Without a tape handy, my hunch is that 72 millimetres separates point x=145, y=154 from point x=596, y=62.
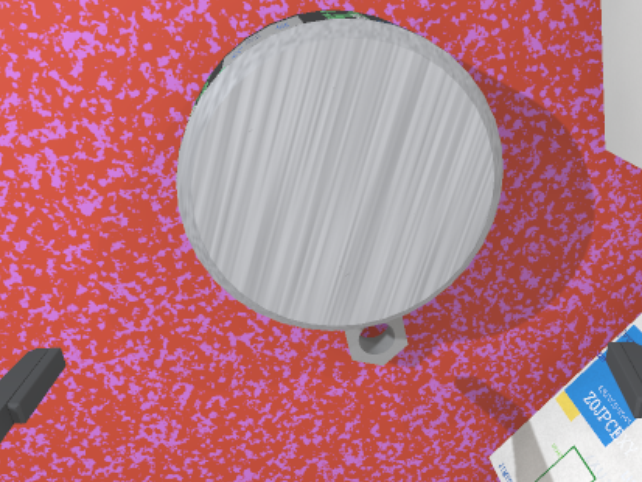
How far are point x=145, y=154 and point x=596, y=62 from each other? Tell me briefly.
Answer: It comes to 139 millimetres.
